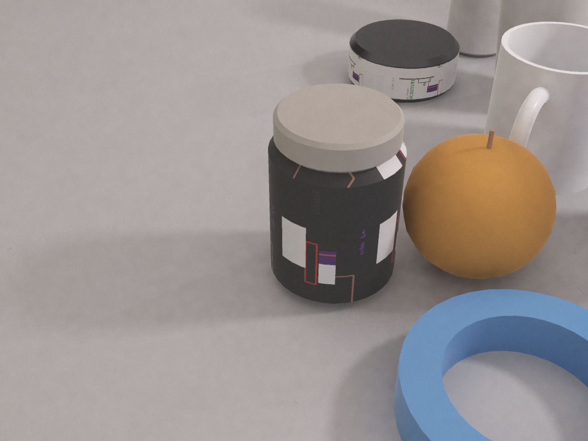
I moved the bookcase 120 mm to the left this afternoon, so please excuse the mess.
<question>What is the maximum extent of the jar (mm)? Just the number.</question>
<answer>110</answer>
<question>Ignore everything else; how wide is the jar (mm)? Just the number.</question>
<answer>64</answer>
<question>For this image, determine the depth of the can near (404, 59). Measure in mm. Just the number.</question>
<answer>521</answer>
